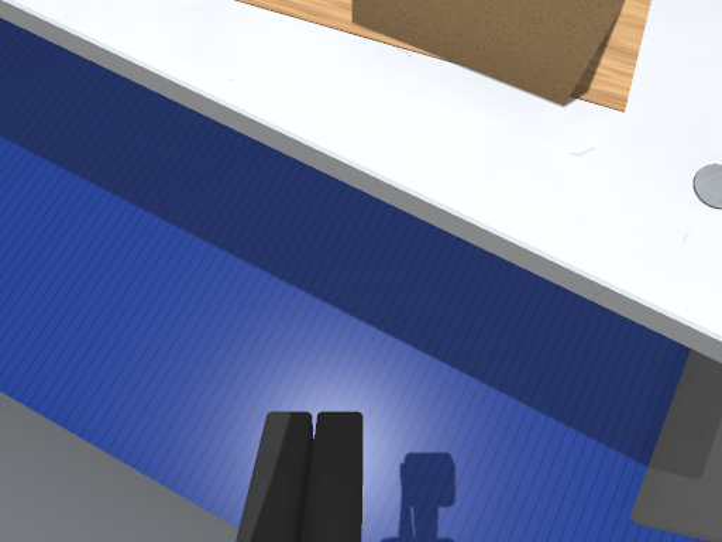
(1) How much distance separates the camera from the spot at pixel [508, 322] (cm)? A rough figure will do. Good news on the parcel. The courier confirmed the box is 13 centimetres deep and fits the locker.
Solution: 110 centimetres
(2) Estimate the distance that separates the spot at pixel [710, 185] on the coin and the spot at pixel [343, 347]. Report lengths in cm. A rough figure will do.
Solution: 81 centimetres
